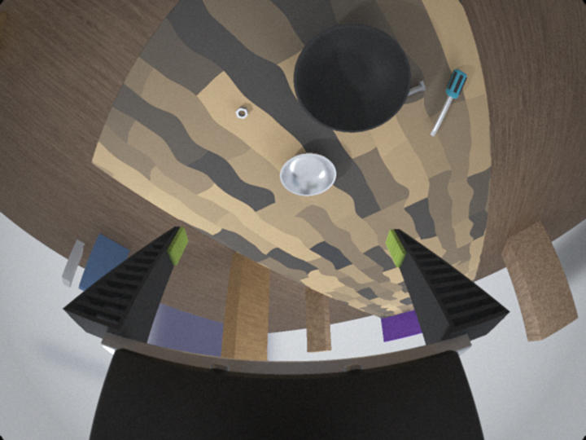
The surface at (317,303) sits 1514 mm from the camera.
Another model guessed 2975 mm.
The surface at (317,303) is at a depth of 1514 mm.
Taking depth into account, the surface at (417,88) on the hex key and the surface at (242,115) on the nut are 263 mm apart.
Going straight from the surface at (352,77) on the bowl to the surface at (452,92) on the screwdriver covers 157 mm.
